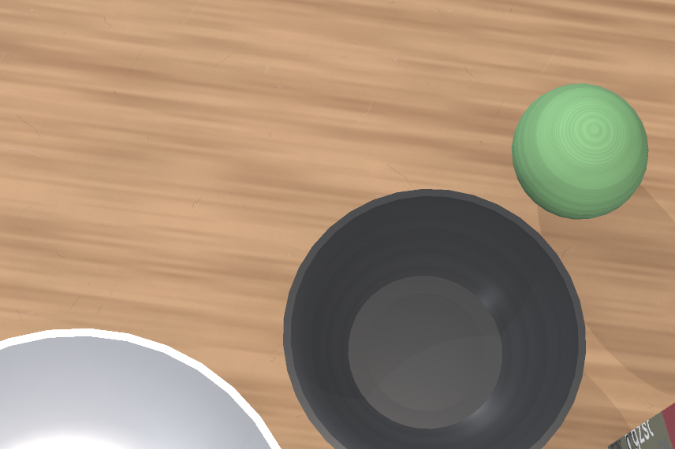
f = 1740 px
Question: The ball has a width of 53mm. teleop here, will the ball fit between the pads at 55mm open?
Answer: Yep

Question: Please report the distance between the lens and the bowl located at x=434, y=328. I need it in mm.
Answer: 691

